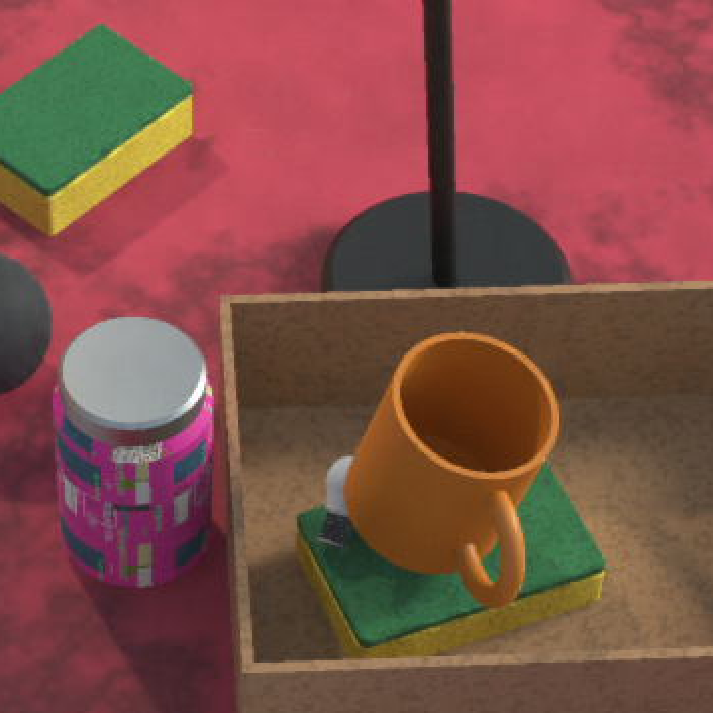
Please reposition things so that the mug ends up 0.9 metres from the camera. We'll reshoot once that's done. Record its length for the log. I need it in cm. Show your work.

Depth ≈ 123.2 cm
Endpoints: (414, 570), (518, 351)
Apparent span = √((518 - 414)² + (570 - 351)²) = 242 px
Focal length ≈ 3010 px
Real span = depth × apparent span / focal length = 123.2 × 242 / 3010 = 9.9 cm
